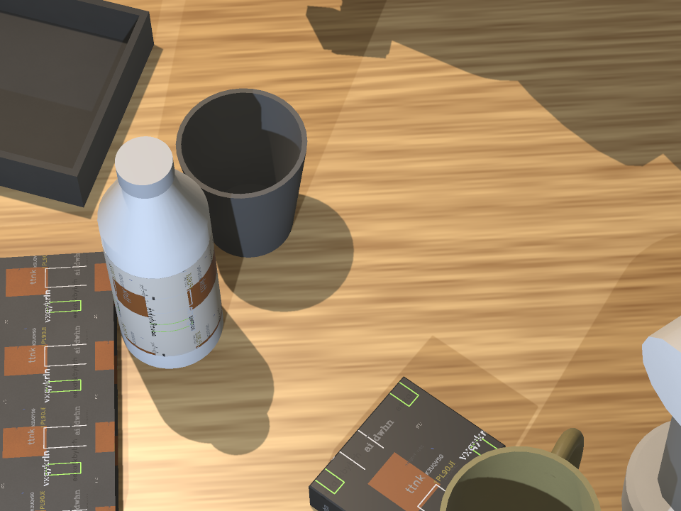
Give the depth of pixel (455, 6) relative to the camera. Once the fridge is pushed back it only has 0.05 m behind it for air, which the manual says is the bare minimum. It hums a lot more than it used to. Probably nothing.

1.44 m

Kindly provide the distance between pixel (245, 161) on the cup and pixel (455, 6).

0.18 m

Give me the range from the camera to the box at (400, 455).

1.25 m

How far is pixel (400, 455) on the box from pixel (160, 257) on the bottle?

0.17 m

